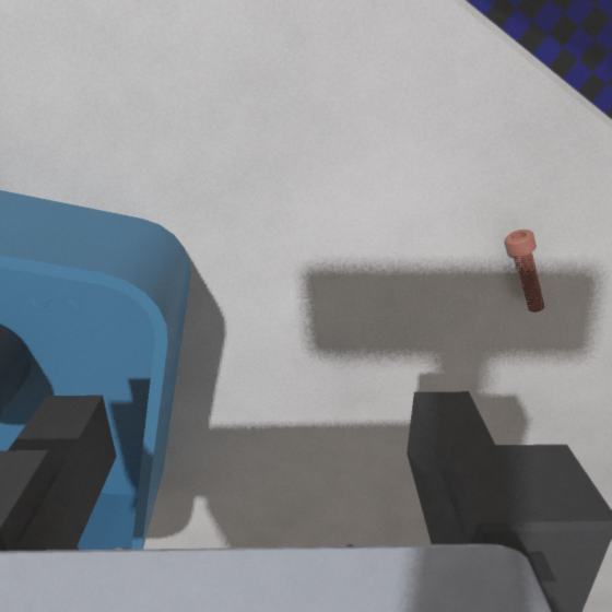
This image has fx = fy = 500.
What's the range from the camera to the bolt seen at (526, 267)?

~14.8 centimetres

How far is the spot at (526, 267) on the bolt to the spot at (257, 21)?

~9.9 centimetres

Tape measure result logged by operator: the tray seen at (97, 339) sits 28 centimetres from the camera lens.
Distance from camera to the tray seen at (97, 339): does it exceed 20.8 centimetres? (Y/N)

Y

